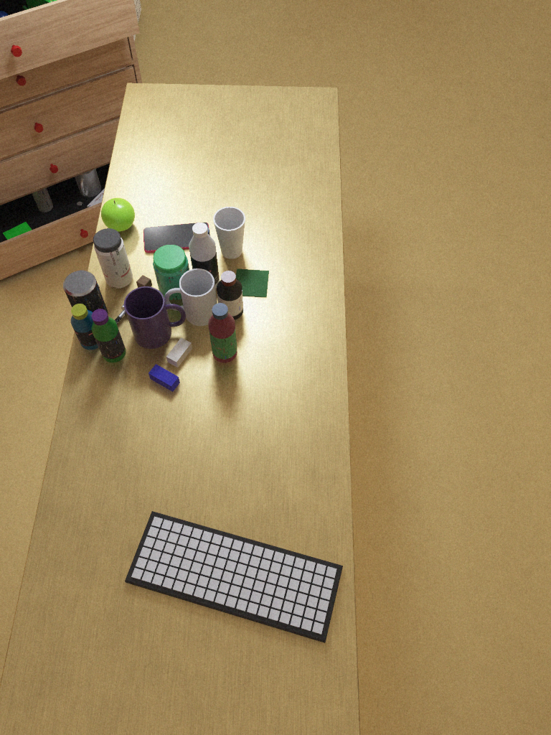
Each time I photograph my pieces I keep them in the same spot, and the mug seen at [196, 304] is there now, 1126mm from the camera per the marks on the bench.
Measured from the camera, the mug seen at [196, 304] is 1126mm away.
